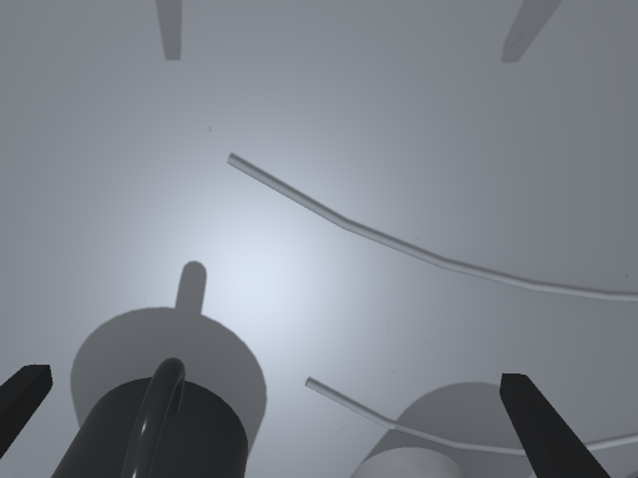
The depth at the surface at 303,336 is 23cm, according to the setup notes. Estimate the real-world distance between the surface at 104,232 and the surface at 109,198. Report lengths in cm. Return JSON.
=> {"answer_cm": 1.4}
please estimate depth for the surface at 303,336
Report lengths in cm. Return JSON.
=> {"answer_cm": 23}
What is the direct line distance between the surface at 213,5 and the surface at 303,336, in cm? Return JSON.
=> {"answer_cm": 13}
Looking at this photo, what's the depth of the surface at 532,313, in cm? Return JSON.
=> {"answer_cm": 22.7}
